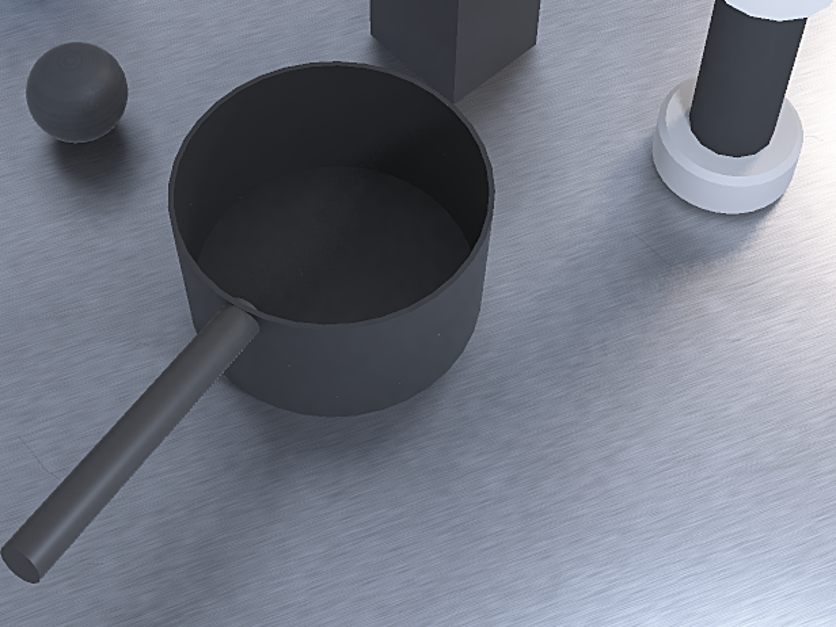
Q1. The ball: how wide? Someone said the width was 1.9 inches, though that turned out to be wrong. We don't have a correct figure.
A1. 2.3 inches.

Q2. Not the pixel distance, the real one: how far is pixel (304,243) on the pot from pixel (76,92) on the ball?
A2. 6.2 inches.

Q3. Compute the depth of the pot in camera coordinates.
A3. 38.3 inches.

